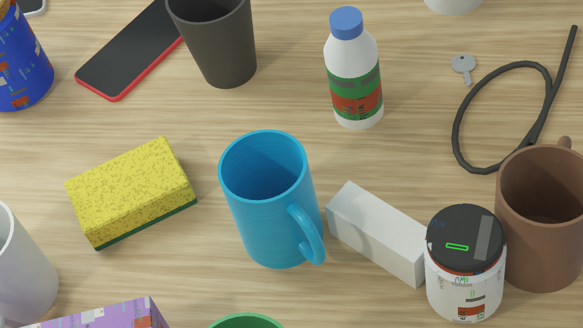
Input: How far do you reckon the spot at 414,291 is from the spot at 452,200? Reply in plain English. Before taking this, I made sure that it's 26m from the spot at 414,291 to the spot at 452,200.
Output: It looks closer to 0.1m, so I'd double-check that 26m.
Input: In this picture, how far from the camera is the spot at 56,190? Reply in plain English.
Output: Approximately 0.871m.
